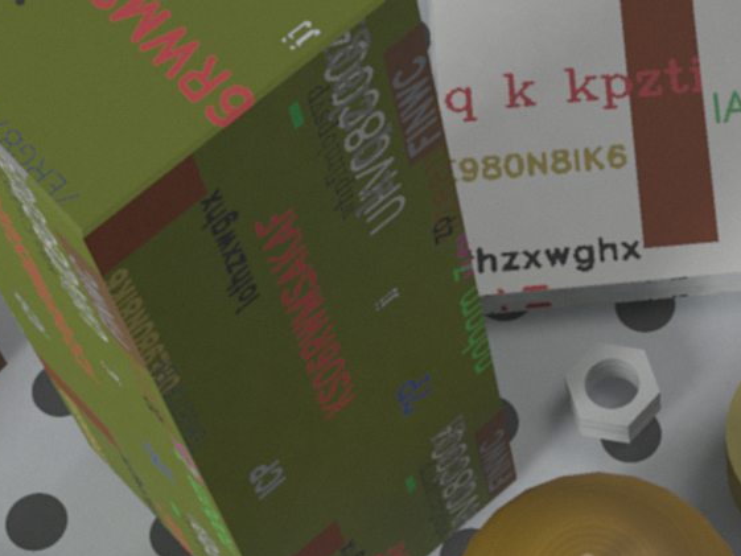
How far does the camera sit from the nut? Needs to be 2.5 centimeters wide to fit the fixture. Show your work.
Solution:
Actual size: about 2.0 cm
Edge pixels: (571, 407), (653, 376)
Apparent size = sqrt((653 - 571)^2 + (407 - 376)^2) = 88 px
Focal length: about 2670 px
Depth = focal length * actual size / apparent size = 2670 * 2.0 / 88 = 60.7 cm
